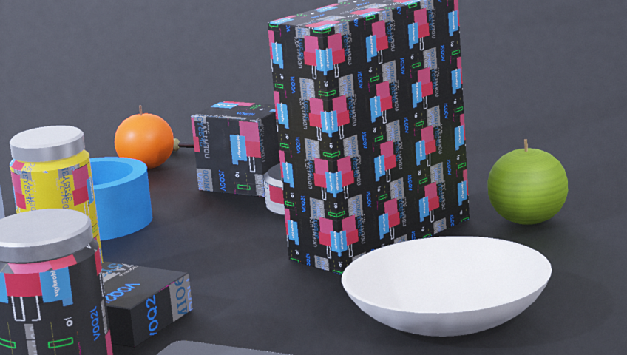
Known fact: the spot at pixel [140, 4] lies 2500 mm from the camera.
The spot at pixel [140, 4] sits 2500 mm from the camera.
